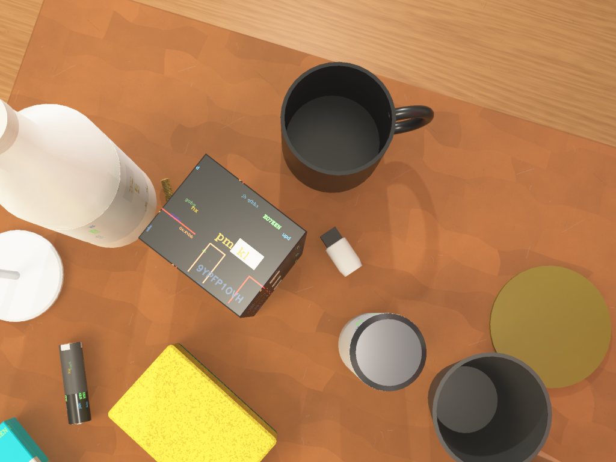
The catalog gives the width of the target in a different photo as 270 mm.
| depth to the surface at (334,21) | 1506 mm |
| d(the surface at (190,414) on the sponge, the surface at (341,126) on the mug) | 272 mm |
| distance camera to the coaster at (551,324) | 683 mm |
